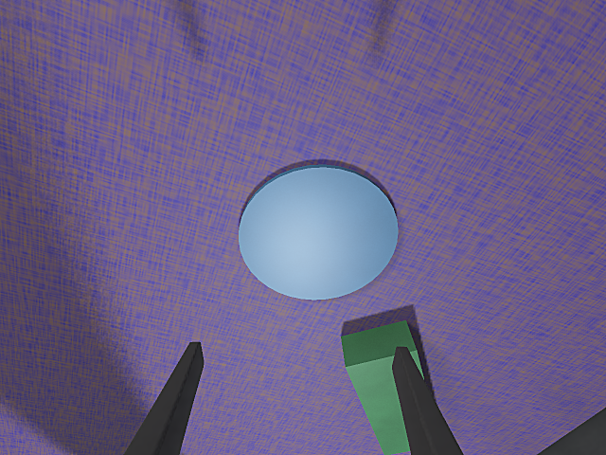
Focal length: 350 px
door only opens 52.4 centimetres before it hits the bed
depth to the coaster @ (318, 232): 21.1 centimetres
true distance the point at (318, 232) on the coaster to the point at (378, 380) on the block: 12.3 centimetres
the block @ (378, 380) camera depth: 25.4 centimetres
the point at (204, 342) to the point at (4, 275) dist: 13.6 centimetres
